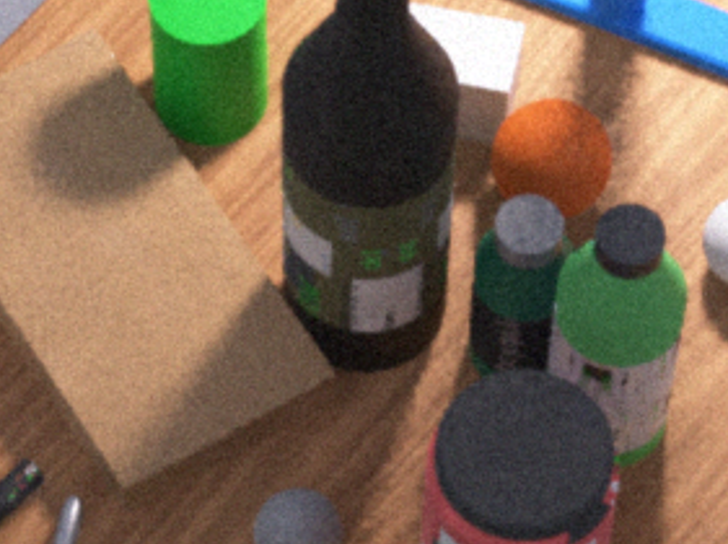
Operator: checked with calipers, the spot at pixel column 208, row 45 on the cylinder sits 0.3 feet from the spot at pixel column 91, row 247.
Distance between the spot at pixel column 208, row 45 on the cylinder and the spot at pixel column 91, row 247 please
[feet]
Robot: 0.3 feet
